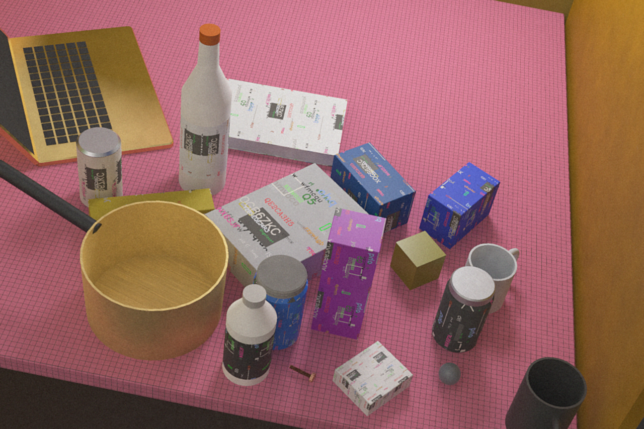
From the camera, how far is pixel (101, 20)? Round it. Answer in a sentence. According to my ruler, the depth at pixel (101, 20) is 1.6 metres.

It's 1.6 metres.

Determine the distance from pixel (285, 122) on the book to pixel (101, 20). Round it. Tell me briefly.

0.4 metres

